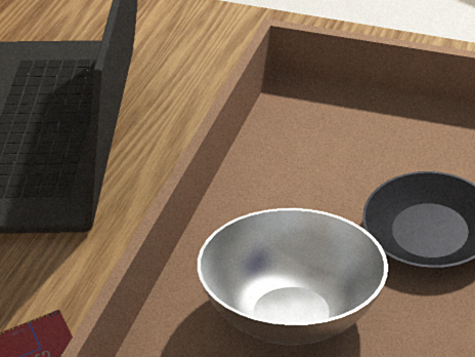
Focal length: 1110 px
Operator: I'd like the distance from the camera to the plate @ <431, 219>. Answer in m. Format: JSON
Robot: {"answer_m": 1.246}
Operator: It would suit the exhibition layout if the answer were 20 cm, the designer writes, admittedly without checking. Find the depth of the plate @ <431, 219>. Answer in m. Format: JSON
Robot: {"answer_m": 1.246}
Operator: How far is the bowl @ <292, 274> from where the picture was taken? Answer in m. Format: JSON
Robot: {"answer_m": 1.169}
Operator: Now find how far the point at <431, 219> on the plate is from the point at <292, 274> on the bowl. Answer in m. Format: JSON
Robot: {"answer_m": 0.177}
